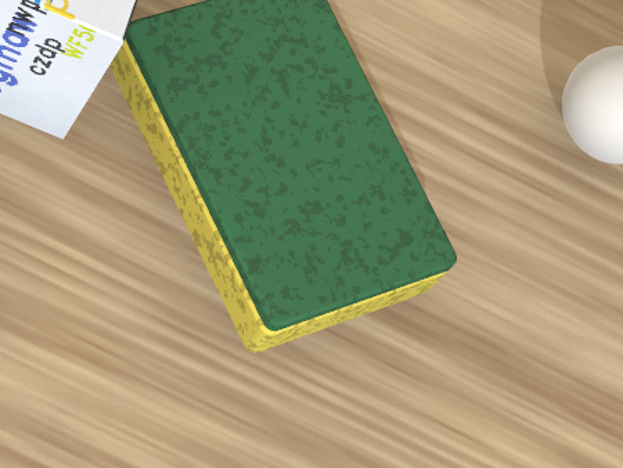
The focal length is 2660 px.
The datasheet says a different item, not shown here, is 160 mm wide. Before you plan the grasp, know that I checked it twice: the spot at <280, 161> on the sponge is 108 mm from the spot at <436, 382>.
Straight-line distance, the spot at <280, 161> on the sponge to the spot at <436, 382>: 108 mm.
